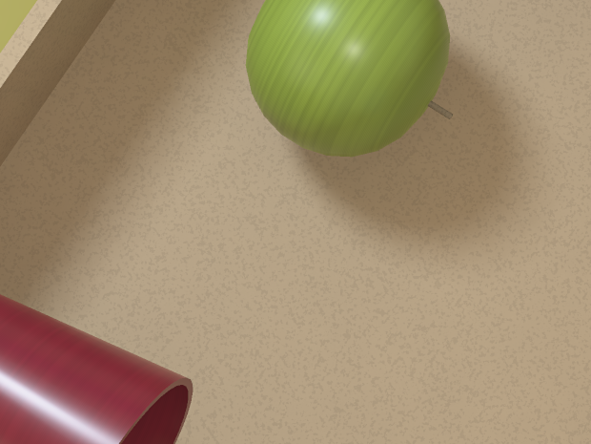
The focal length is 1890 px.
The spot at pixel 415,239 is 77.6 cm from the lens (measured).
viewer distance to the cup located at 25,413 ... 65.3 cm
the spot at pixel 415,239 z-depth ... 77.6 cm
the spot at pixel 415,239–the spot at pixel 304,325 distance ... 5.8 cm
